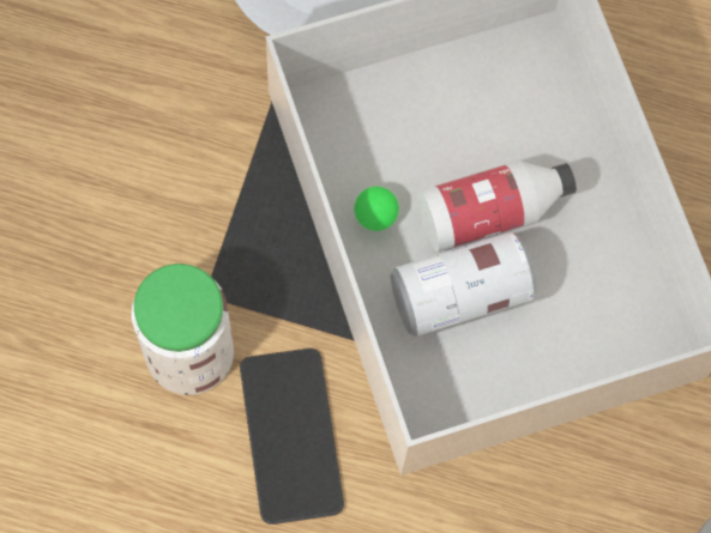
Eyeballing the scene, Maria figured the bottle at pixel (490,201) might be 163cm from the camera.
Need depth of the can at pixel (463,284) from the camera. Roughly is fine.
156cm.
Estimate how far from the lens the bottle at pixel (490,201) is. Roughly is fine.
159cm.
